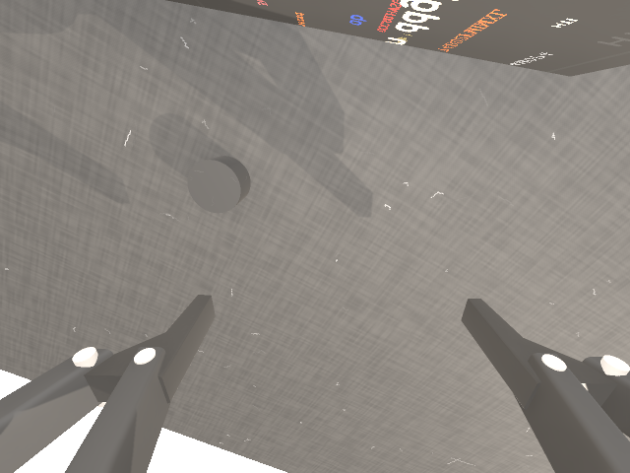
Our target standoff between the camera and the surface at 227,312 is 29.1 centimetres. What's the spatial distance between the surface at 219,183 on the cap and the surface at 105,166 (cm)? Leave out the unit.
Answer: 5.4
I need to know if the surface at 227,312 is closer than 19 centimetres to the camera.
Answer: yes
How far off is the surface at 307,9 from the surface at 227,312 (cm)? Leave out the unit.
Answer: 12.8
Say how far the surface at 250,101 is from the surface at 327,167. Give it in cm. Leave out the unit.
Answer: 3.7
